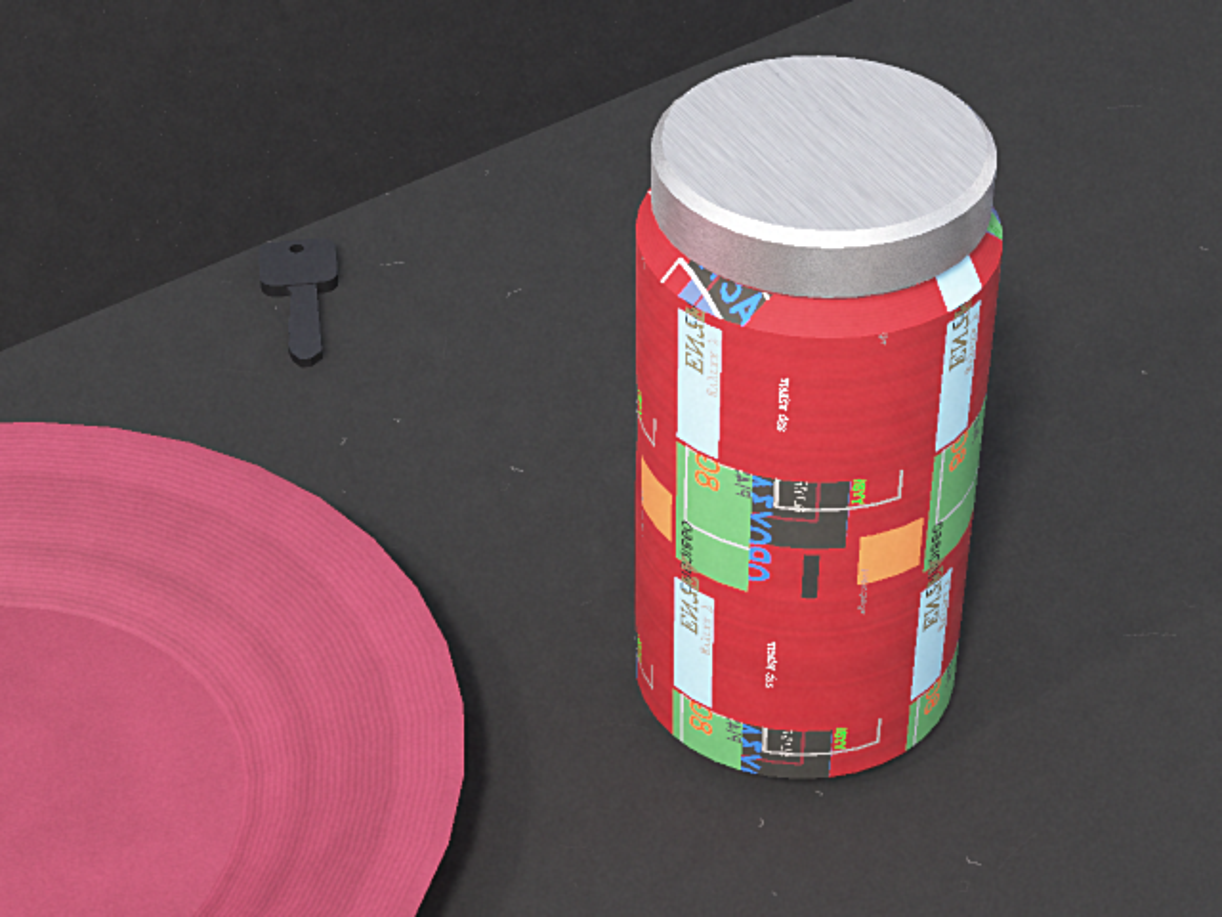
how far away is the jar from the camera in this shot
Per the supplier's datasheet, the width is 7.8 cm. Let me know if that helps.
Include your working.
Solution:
Actual span = 7.8 cm (as stated)
Edges: (636, 417), (982, 417)
Span in pixels = 982 - 636 = 346 px
Focal length ≈ 2560 px
Depth = focal length × actual span / span in pixels = 2560 × 7.8 / 346 = 57.7 cm
